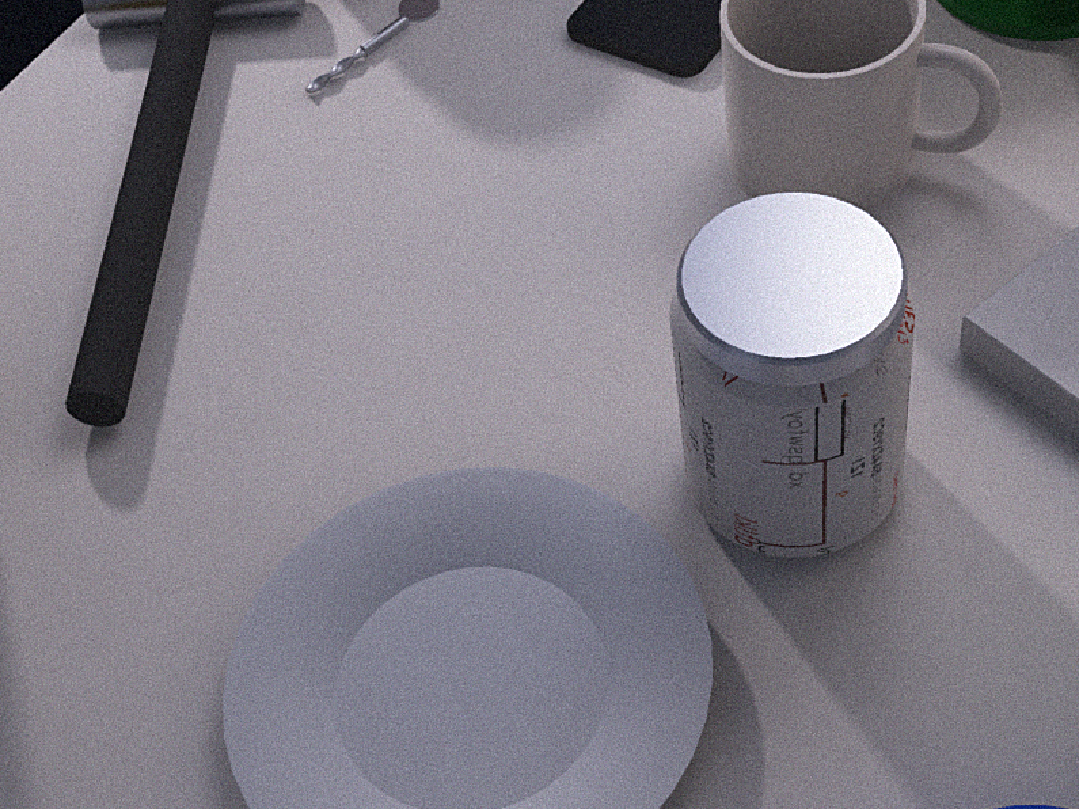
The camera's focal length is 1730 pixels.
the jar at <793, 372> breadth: 8.2cm.
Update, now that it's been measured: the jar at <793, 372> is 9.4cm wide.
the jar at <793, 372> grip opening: 9.4cm.
